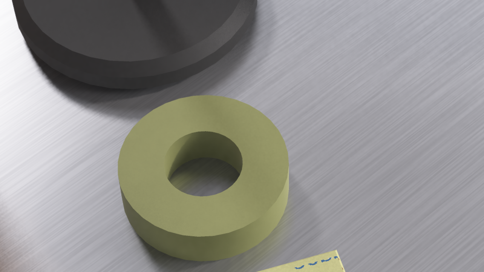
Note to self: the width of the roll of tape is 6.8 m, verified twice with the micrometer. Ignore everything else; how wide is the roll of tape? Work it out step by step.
6.8 m can't be right, so I'll go by the picture.
Distance ≈ 55.0 cm
Edge pixels: (118, 178), (288, 178)
Size in the image = 288 − 118 = 170 px
Focal length ≈ 1370 px
Actual size = distance × size in the image ÷ focal length = 55.0 × 170 ÷ 1370 = 6.8 cm
